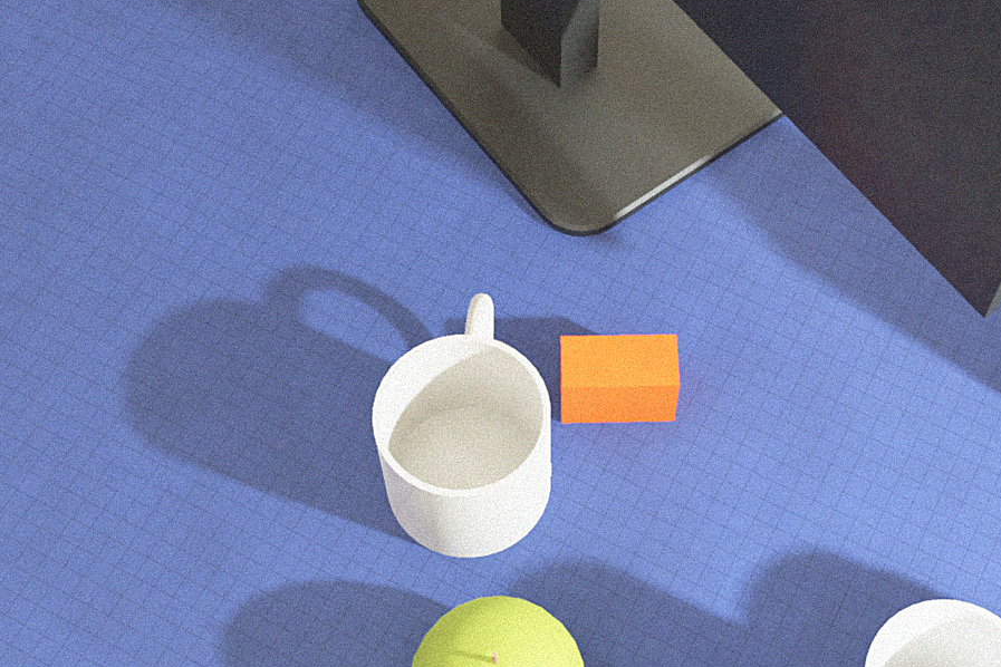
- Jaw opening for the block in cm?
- 5.6 centimetres
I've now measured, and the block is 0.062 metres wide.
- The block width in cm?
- 6.2 centimetres
